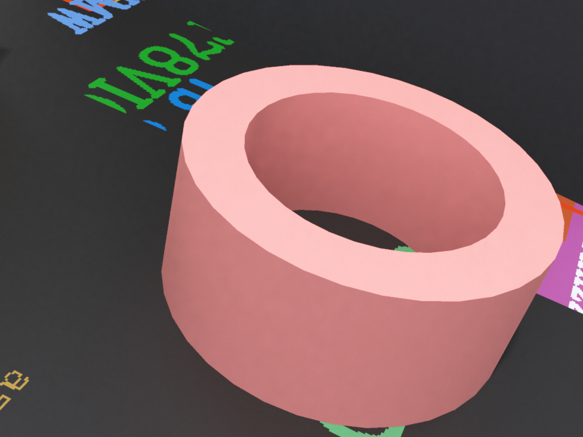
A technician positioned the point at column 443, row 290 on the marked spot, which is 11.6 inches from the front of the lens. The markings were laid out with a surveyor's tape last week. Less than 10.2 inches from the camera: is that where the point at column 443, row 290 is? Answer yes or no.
no
